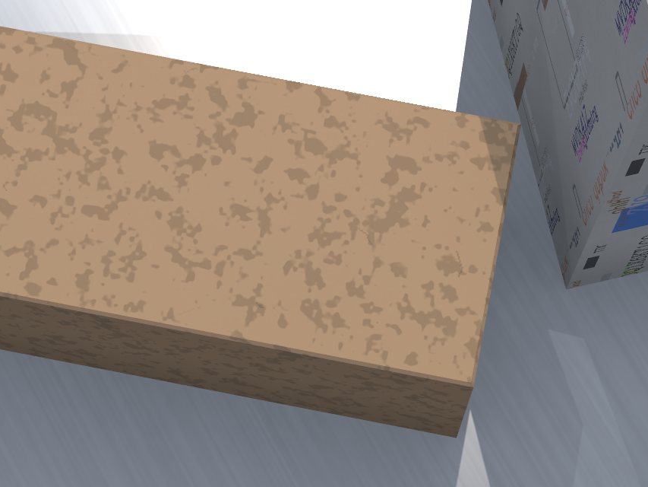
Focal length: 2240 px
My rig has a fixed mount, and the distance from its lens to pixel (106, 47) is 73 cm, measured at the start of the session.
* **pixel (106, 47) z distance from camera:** 73 cm
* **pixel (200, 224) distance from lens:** 71.4 cm
